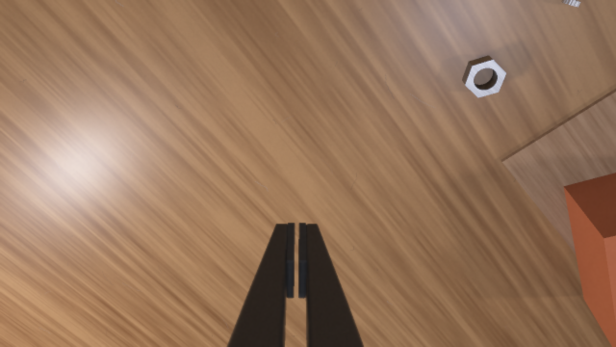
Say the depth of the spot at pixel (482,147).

The camera is 8.9 inches from the spot at pixel (482,147).

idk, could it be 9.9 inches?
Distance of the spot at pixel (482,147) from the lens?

Estimated at 8.9 inches.

